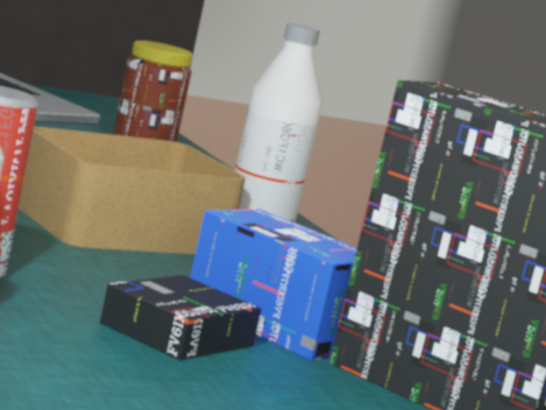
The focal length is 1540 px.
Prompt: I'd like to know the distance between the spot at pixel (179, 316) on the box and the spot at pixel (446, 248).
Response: Approximately 18.3 cm.

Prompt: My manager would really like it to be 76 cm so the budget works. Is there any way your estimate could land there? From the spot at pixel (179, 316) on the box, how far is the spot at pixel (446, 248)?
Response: Just about 18.3 cm.

